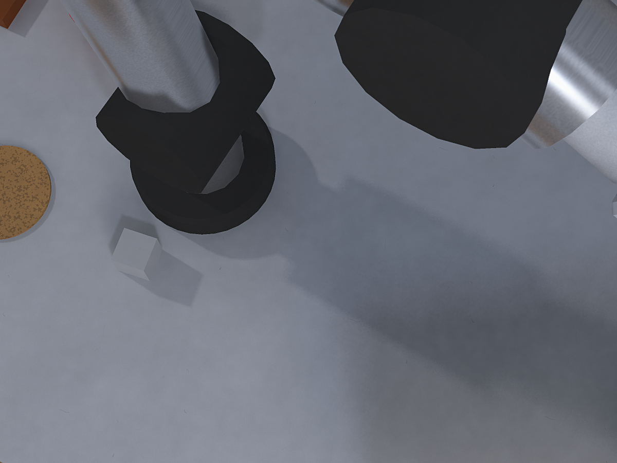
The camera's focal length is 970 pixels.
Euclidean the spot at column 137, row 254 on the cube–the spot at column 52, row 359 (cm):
12
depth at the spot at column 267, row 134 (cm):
88.9
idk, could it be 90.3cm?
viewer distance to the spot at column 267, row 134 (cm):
88.9
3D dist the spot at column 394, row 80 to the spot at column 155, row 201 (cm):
43.8
